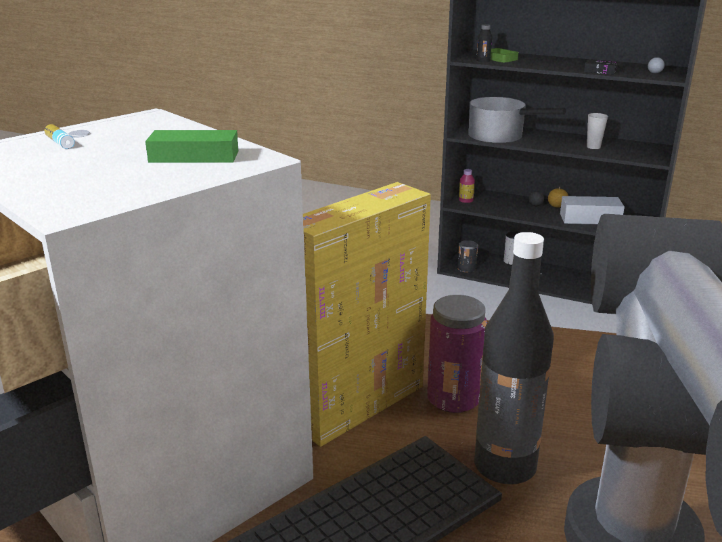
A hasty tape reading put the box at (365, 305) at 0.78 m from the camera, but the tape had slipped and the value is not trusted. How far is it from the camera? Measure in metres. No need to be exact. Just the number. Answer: 0.93
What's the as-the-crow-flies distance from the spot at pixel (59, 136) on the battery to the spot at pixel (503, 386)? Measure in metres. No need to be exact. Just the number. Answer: 0.53
